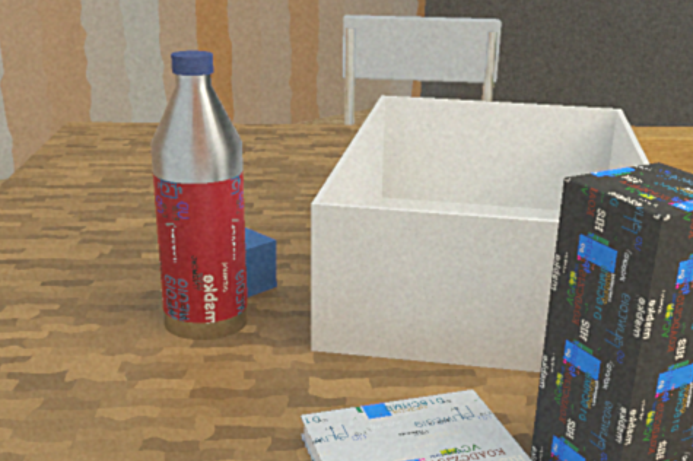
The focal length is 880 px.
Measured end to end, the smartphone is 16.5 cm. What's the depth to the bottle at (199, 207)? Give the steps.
Physical span ~ 21.9 cm
Edge pixels: (191, 52), (206, 339)
Span in the image = sqrt((206 - 191)**2 + (339 - 52)**2) = 287 px
Distance from the camera = focal length * physical span / span in the image = 880 * 21.9 / 287 = 67.1 cm
